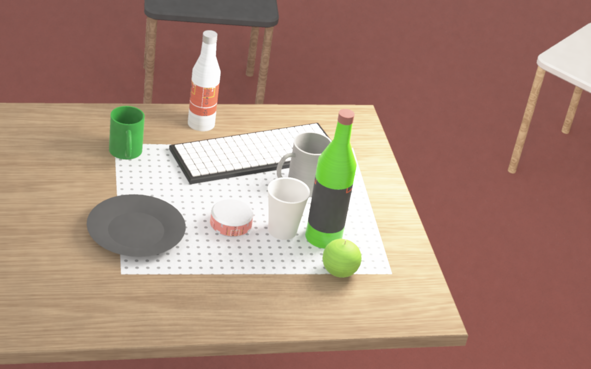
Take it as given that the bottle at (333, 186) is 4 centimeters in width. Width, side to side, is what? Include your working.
Actual span = 4.0 cm (your figure)
So the width is 4.0 cm.
